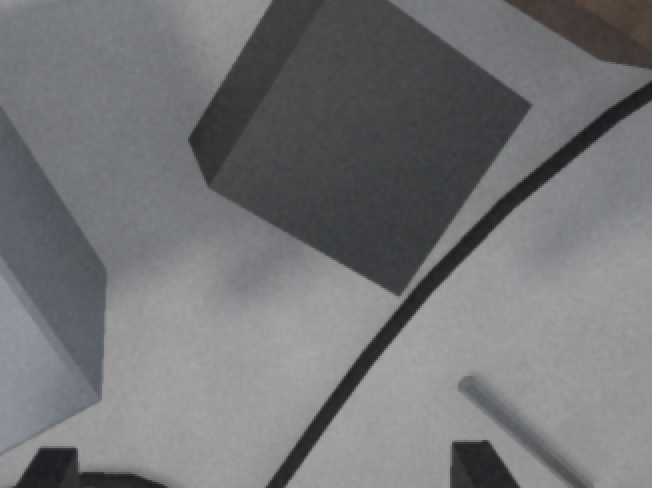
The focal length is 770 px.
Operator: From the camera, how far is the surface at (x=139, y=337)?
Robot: 0.178 m.
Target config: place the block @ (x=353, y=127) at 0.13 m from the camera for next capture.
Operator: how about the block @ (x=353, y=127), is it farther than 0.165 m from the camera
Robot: no
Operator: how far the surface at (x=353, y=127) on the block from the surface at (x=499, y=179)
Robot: roughly 0.068 m
